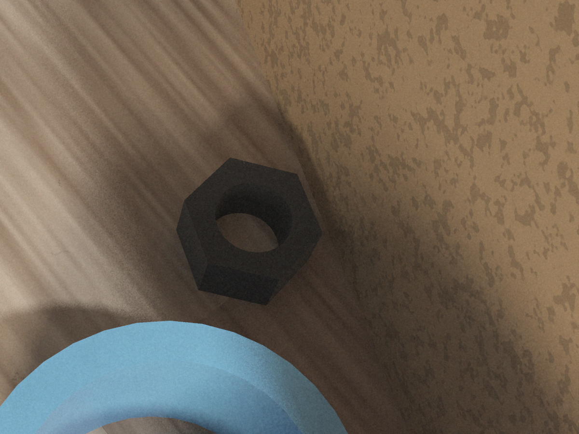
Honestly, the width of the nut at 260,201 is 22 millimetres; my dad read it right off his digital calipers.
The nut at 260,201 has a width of 22 millimetres.
